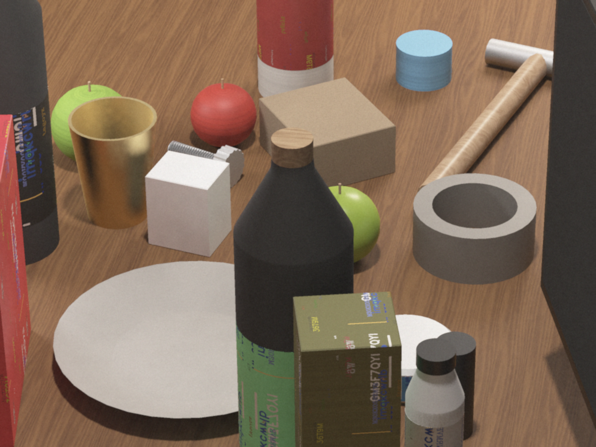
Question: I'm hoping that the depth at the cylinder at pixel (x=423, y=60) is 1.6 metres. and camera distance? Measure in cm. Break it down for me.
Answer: Actual size: about 5.6 cm
Opposite edges: (396, 60), (451, 60)
Apparent size = 451 - 396 = 55 px
Focal length: about 2340 px
Distance = focal length * actual size / apparent size = 2340 * 5.6 / 55 = 238.3 cm
